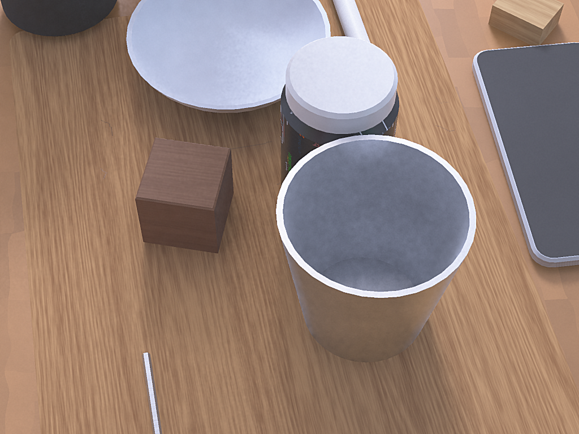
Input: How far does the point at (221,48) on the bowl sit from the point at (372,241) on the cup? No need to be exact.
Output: 18 centimeters
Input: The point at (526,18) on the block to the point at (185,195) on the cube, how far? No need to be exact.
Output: 26 centimeters
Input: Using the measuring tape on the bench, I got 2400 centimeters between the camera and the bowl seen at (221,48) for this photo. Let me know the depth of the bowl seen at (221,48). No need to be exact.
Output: That 2400 centimeters doesn't fit this picture. I'd estimate 65 centimeters.
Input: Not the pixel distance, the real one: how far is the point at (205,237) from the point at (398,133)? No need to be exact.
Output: 14 centimeters
